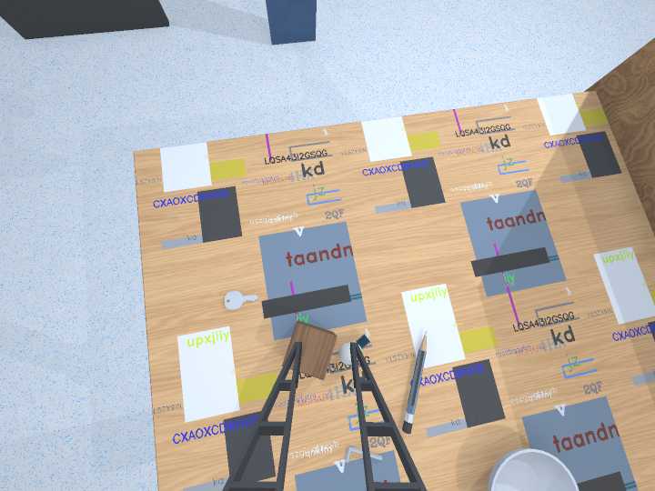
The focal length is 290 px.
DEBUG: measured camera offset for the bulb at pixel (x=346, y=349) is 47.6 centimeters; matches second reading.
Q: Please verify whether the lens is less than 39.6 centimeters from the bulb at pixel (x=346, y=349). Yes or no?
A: no
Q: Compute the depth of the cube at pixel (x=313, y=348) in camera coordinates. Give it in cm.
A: The camera is 43.9 centimeters from the cube at pixel (x=313, y=348).
